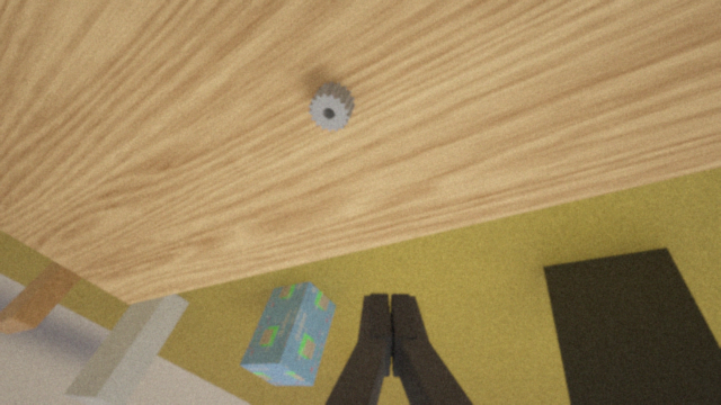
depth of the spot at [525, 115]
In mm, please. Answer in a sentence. Along the camera's viewing axis, the spot at [525, 115] is 230 mm out.
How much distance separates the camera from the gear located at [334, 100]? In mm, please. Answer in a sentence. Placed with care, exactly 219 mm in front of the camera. In camera coordinates, the gear located at [334, 100] has a depth of 219 mm.
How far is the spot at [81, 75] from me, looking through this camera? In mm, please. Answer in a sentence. Relative to the camera, the spot at [81, 75] sits at a depth of 272 mm.
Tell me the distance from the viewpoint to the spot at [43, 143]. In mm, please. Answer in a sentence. The camera is separated from the spot at [43, 143] by 344 mm.
